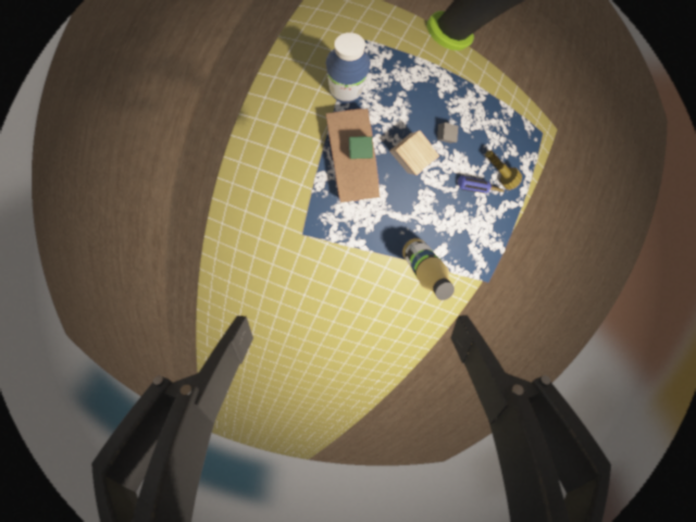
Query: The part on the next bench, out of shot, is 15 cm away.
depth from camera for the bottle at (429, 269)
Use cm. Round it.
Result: Its depth is about 33 cm.
